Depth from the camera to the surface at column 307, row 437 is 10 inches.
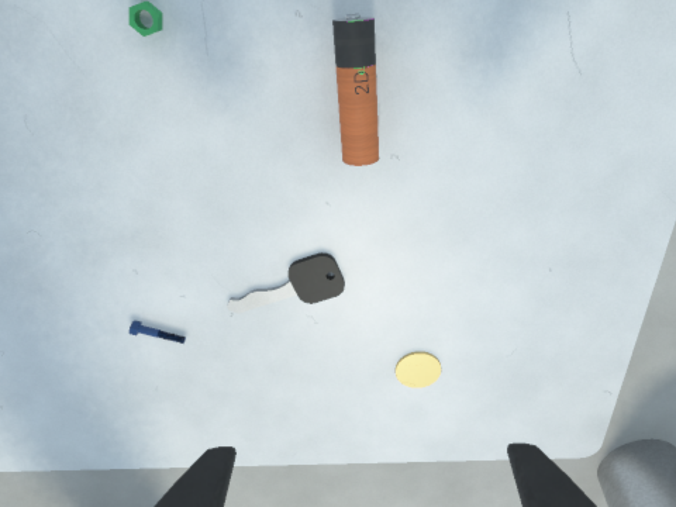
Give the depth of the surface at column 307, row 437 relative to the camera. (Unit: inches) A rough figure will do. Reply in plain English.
The answer is 10 inches.
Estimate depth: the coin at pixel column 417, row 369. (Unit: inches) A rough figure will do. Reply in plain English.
The depth is 9 inches.
